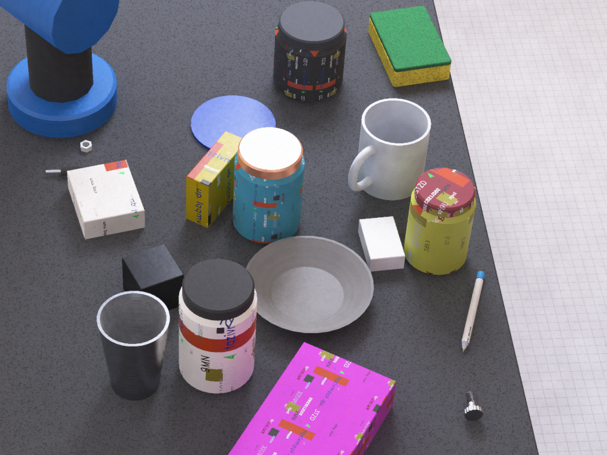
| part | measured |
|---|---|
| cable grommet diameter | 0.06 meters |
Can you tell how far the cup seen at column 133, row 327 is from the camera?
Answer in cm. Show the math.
Actual span: about 6.5 cm
Edges: (103, 352), (166, 338)
Span in pixels = sqrt((166 - 103)^2 + (352 - 338)^2) = 65 px
Focal length: about 1660 px
Depth = focal length * actual span / span in pixels = 1660 * 6.5 / 65 = 166.0 cm
